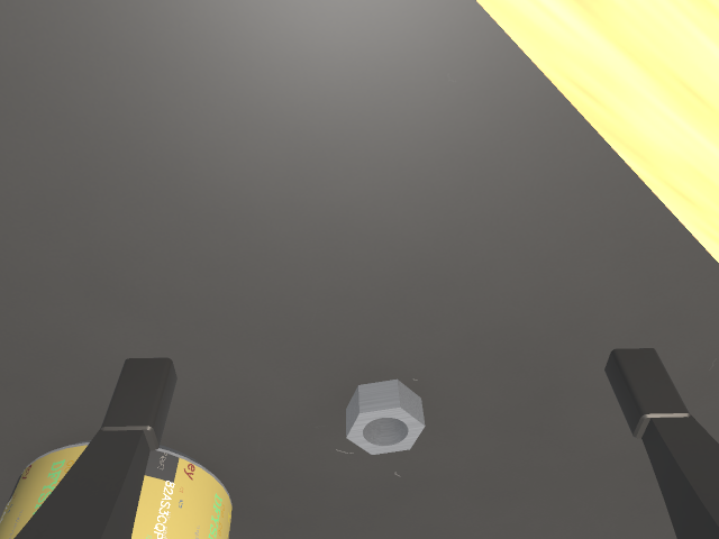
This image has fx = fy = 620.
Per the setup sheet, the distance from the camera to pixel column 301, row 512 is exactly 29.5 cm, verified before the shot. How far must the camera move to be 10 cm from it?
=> 19.5 cm
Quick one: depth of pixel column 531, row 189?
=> 18.8 cm
